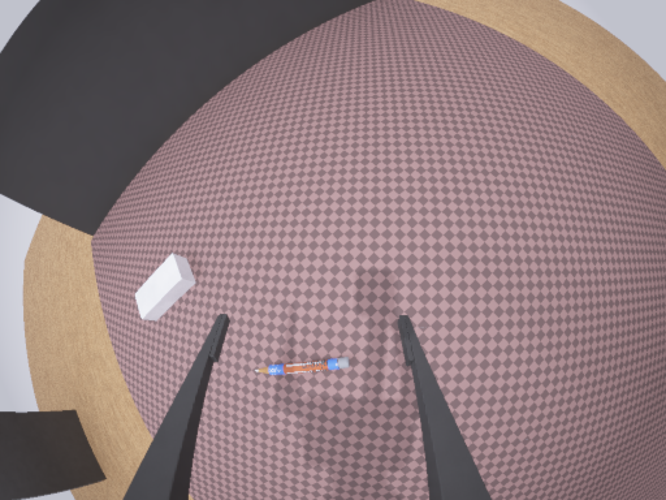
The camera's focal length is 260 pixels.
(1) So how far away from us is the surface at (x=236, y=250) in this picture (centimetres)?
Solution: 29.2
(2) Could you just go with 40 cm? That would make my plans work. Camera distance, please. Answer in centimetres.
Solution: 29.2
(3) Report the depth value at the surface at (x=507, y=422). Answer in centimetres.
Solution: 17.3
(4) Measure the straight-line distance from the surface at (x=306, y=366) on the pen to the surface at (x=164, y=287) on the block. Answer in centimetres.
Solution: 20
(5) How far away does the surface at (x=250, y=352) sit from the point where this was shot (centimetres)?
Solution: 25.4
